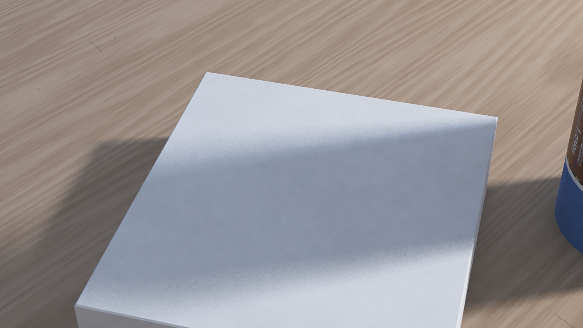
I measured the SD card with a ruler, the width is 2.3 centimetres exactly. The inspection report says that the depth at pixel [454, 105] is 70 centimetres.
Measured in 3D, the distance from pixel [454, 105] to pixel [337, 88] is 8 centimetres.
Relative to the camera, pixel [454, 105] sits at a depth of 70 centimetres.
